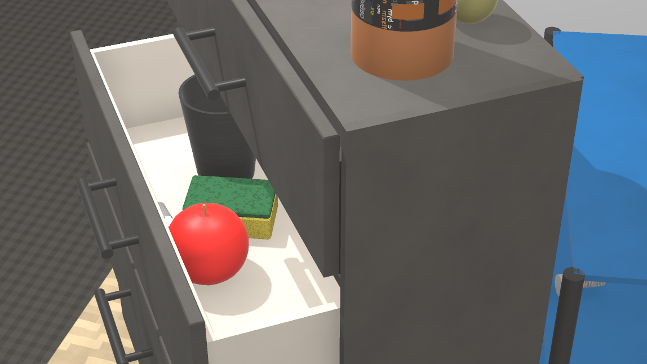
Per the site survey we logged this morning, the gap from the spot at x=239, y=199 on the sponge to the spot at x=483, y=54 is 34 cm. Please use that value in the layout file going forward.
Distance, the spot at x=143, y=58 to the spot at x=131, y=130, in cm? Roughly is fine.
9

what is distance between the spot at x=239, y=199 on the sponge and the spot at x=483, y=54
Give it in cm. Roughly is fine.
34

